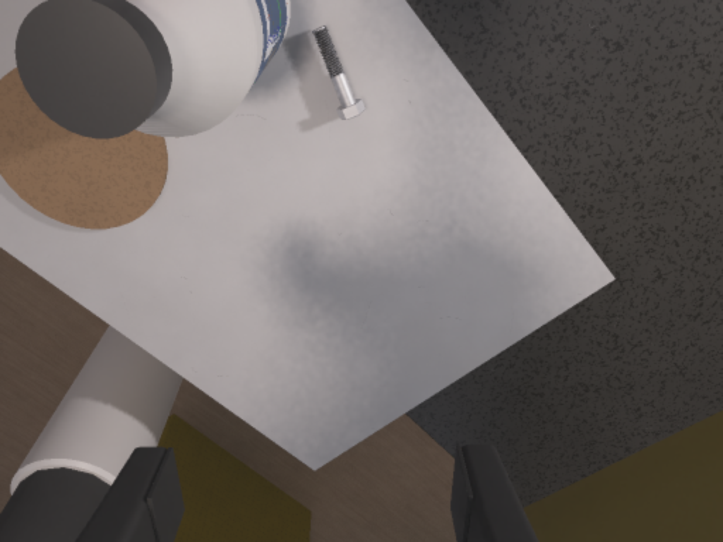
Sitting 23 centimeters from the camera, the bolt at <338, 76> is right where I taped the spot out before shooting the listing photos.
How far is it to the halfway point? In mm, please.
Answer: That would be 115 millimetres.
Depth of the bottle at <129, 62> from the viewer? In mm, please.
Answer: The bottle at <129, 62> has a depth from the camera of 101 millimetres.
